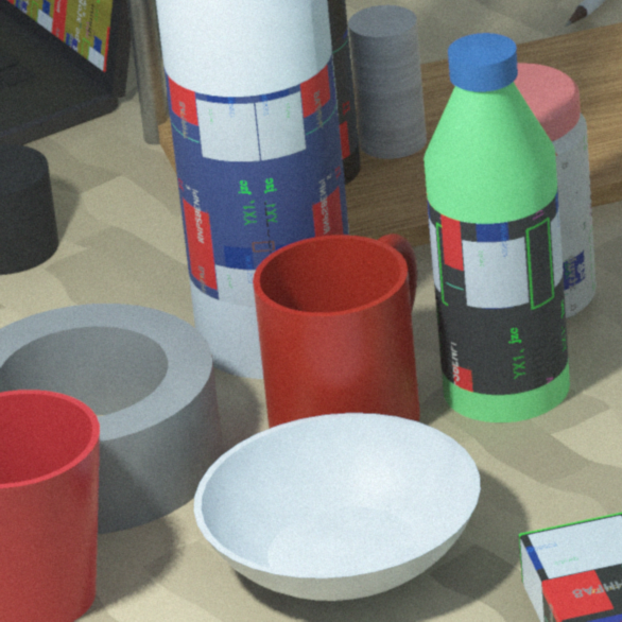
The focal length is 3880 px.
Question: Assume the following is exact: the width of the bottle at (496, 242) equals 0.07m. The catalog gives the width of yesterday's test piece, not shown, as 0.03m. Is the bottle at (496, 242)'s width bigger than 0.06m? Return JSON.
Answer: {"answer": true}

